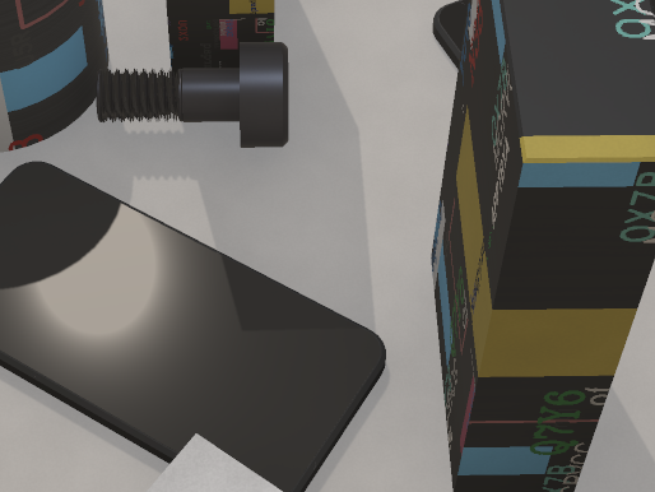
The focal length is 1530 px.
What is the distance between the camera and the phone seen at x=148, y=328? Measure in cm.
approximately 50.5 cm
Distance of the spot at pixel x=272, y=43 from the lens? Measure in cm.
approximately 54.3 cm
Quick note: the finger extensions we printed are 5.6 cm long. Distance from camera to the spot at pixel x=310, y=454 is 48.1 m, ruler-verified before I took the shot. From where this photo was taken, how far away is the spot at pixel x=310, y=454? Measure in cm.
I think there's been a mix-up: it looks like 48.1 cm, not 48.1 m.
